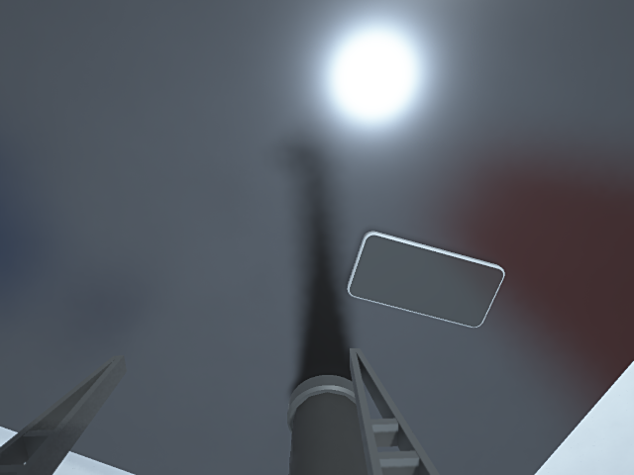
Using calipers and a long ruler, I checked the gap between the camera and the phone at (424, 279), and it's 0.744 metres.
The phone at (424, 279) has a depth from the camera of 0.744 metres.
